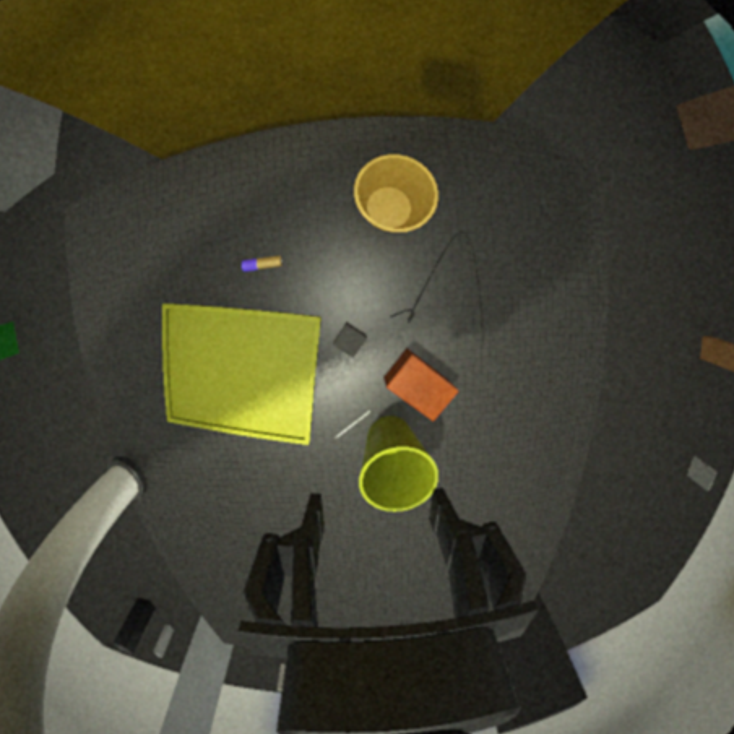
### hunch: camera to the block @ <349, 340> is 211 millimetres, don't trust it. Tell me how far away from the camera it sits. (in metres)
0.387m

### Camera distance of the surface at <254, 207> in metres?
0.364m

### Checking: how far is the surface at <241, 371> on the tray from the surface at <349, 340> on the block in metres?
0.16m

